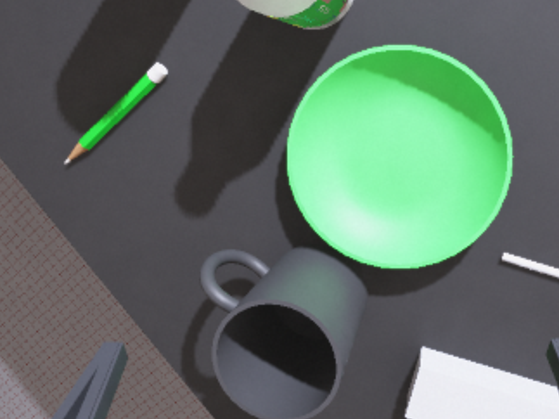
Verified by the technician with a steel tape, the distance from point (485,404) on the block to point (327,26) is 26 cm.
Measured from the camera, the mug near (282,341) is 38.4 cm away.
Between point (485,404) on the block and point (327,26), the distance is 26 cm.
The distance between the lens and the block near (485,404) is 34.8 cm.
